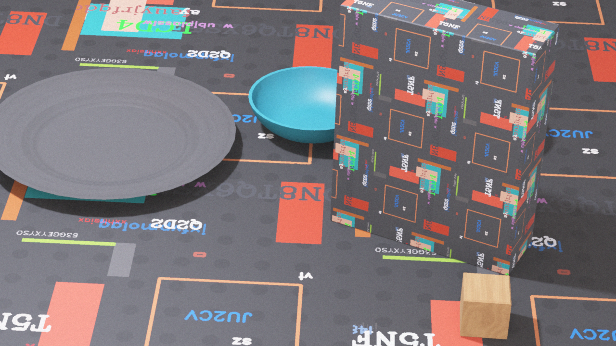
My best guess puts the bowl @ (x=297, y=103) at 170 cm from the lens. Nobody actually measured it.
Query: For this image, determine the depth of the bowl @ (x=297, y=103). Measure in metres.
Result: 1.487 metres
